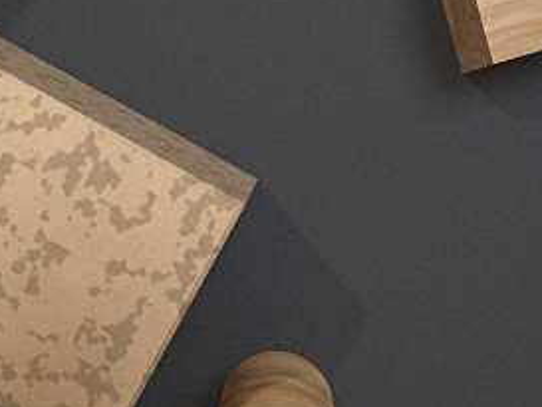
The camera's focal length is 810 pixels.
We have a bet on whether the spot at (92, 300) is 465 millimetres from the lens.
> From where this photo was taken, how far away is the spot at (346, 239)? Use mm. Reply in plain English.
The spot at (346, 239) sits 183 millimetres from the camera.
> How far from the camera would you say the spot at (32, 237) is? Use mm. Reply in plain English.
The distance between the lens and the spot at (32, 237) is 119 millimetres.
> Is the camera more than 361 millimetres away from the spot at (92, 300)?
Nope.
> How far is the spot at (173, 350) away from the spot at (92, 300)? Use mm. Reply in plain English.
Going straight from the spot at (173, 350) to the spot at (92, 300) covers 69 millimetres.
